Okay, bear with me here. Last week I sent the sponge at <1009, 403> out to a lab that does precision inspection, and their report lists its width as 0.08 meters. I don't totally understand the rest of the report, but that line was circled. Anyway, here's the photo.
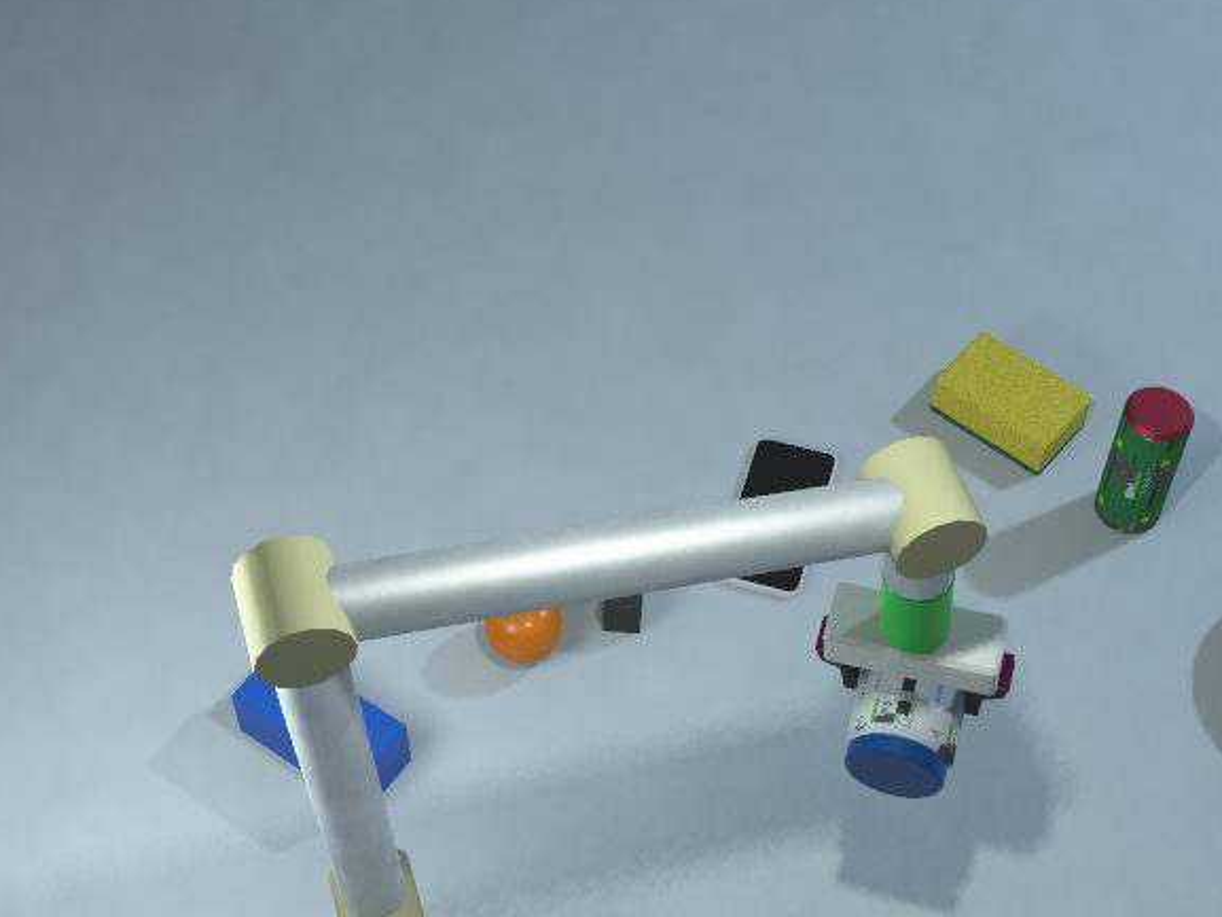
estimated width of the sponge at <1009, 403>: 0.08 meters
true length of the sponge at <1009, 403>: 0.12 meters
